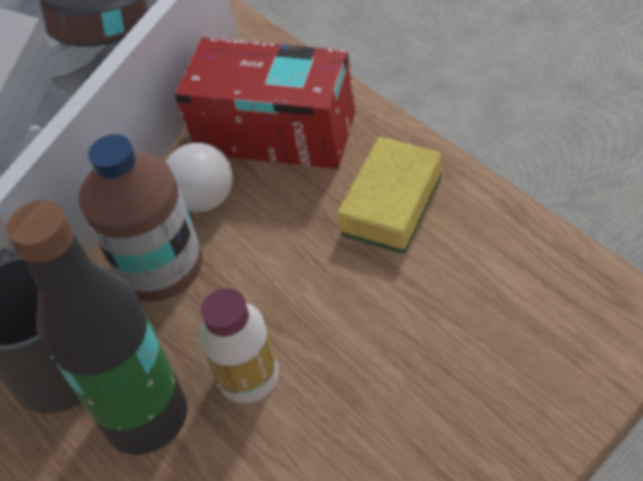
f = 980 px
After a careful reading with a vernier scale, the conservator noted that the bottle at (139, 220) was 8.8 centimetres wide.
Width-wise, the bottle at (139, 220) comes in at 8.8 centimetres.
